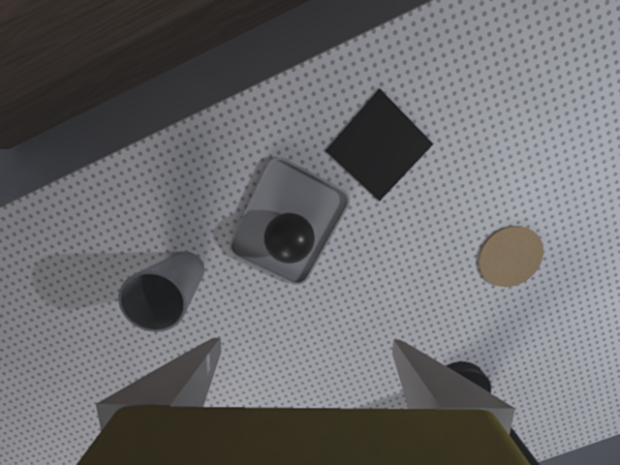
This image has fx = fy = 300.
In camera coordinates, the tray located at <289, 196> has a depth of 41 cm.
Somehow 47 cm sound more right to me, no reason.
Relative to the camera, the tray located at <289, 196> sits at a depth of 41 cm.
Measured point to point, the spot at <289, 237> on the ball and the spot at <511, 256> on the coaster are 33 cm apart.
